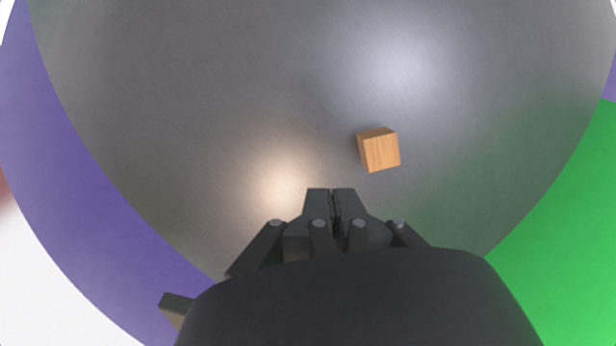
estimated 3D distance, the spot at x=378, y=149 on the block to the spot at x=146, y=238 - 161.3 cm.
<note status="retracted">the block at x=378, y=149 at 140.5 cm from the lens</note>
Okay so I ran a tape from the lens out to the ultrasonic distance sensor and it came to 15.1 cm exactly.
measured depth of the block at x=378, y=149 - 14.1 cm.
